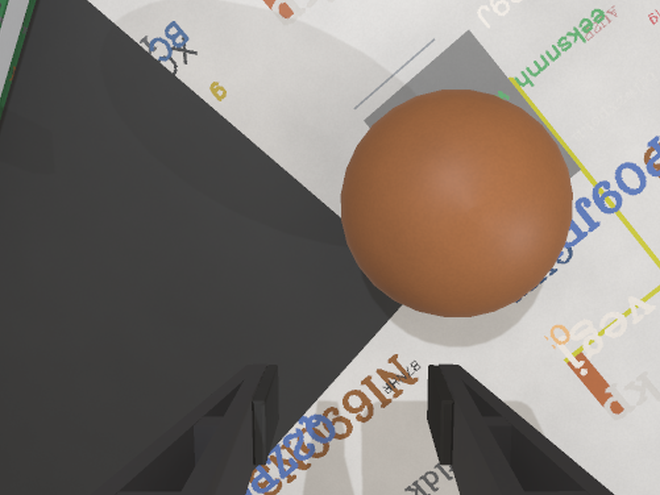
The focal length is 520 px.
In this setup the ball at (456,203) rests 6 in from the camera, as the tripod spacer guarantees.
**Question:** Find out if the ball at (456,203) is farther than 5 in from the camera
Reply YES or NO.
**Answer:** YES

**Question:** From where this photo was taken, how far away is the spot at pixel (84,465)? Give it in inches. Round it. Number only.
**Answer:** 10

